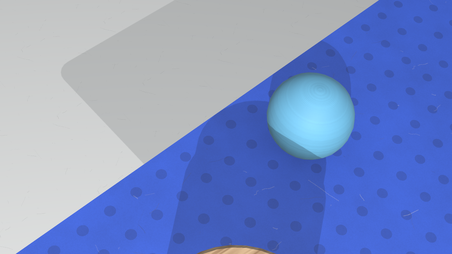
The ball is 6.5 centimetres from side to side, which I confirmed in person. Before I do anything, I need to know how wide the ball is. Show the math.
Actual size ≈ 6.5 cm (given)
Answer: 6.5 cm
